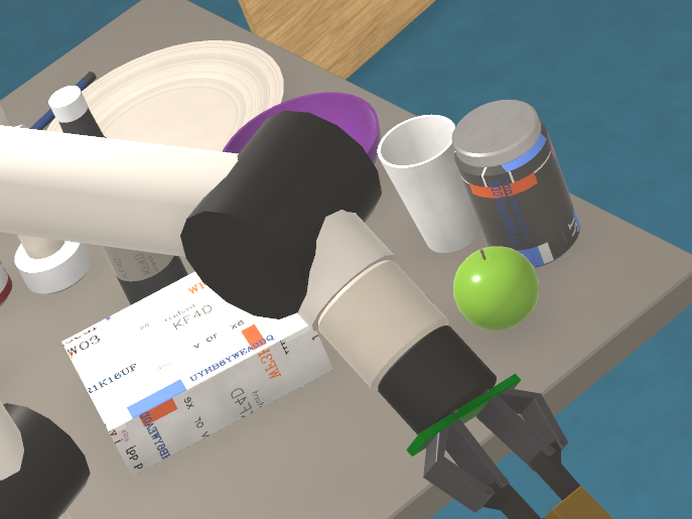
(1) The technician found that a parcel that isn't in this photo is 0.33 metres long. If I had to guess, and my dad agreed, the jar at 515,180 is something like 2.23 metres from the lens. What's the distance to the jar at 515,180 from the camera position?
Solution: The jar at 515,180 sits about 2.2 metres away.
